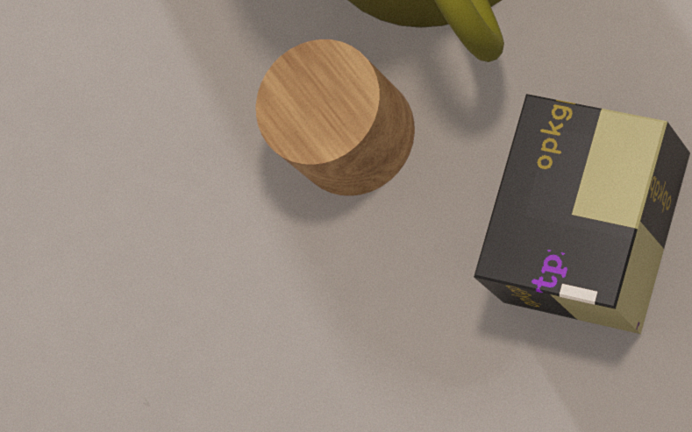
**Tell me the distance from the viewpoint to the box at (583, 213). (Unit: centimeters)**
about 83 cm

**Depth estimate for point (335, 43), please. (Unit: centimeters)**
about 87.3 cm

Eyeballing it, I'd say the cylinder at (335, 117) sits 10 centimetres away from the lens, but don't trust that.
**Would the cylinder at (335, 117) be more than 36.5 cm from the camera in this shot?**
yes

